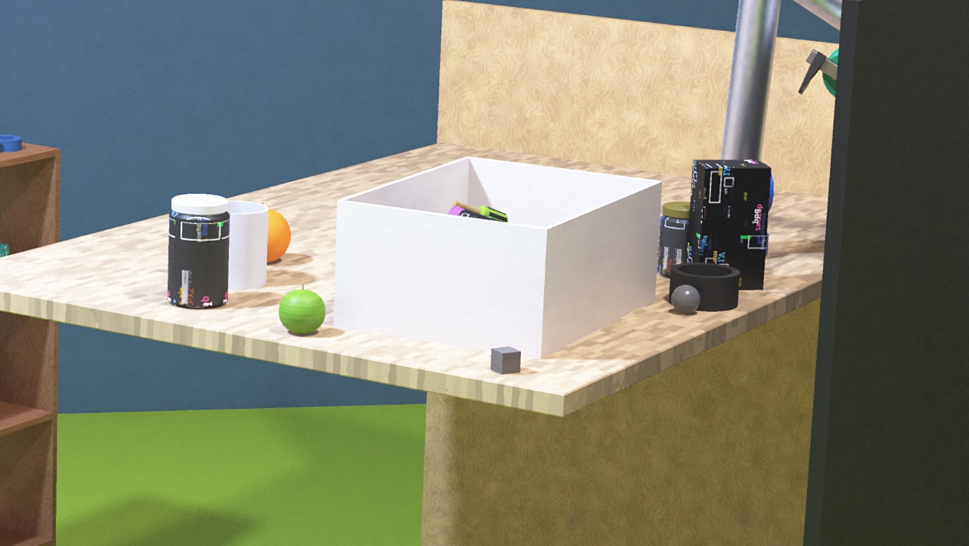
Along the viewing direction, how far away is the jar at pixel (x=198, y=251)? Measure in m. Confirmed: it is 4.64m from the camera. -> 4.64m.
